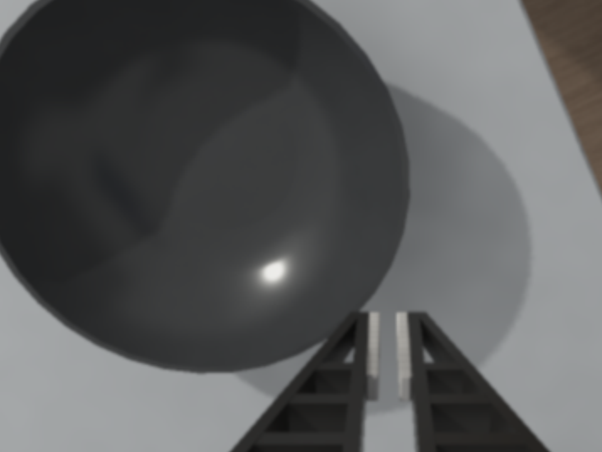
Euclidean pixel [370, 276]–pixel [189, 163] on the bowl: 0.104 meters
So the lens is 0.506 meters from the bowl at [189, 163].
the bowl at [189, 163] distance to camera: 0.506 meters
